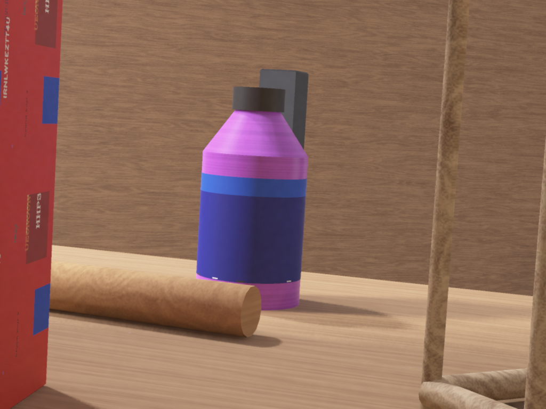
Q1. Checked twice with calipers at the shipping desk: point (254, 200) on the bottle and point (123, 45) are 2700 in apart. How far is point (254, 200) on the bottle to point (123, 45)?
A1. It looks closer to 134.7 in, so I'd double-check that 2700 in.

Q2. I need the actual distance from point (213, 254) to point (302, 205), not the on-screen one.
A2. around 2.3 in

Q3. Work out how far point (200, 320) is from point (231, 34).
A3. around 142.1 in

